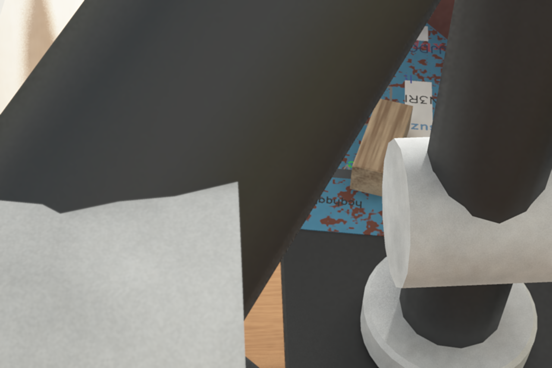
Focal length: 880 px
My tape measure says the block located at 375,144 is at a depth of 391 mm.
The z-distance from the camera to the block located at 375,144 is 391 mm.
